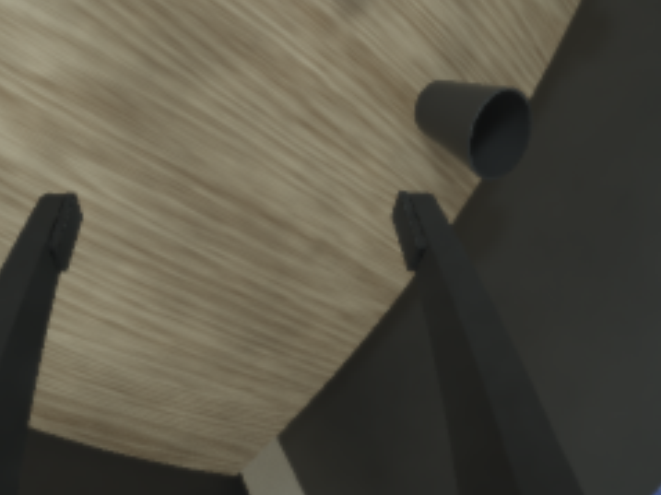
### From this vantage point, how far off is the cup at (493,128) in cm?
approximately 43.5 cm

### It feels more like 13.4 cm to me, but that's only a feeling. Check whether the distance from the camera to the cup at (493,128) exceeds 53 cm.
no

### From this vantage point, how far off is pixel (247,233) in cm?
approximately 42.7 cm

